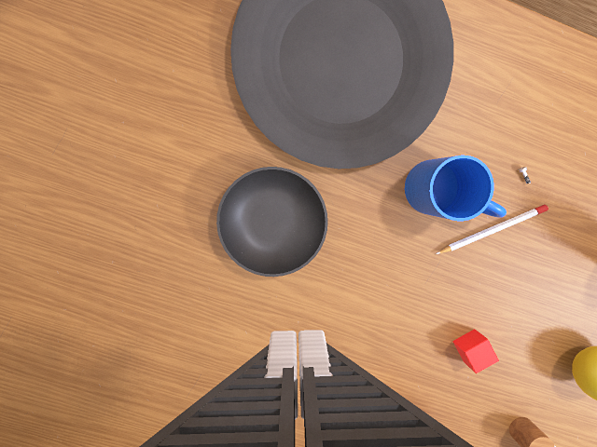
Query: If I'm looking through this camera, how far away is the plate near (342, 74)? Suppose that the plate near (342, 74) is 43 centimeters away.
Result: 43 centimeters.
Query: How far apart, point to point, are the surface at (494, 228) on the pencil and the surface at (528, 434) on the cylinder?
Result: About 26 centimeters.
